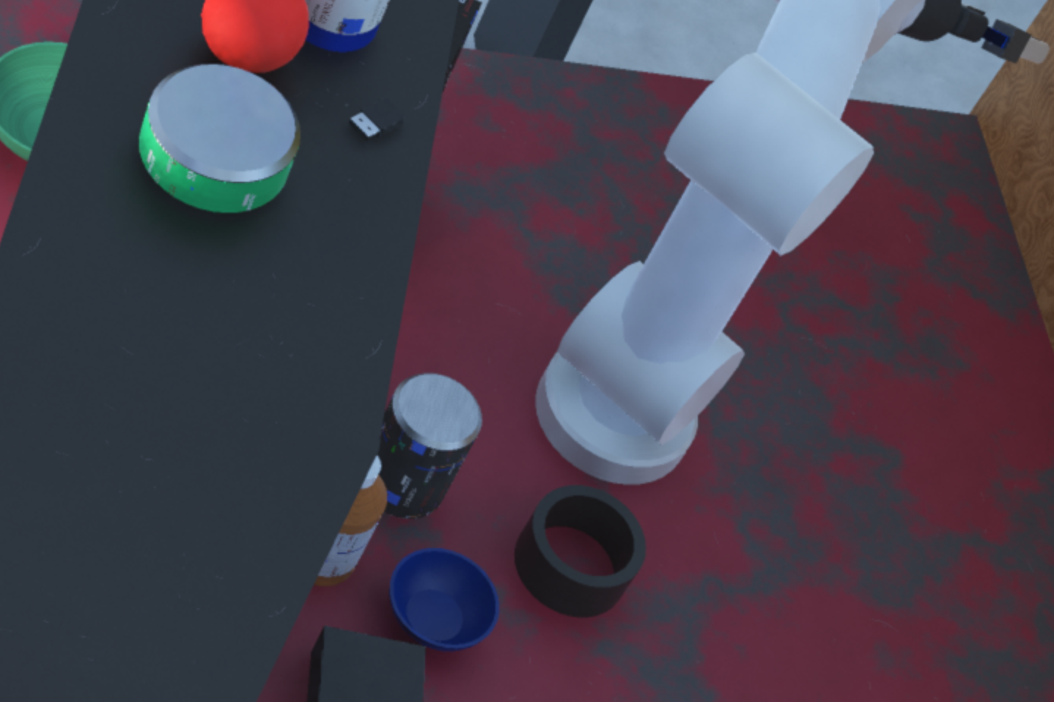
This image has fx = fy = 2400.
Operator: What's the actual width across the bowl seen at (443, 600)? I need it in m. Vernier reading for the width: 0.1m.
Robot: 0.1m wide.
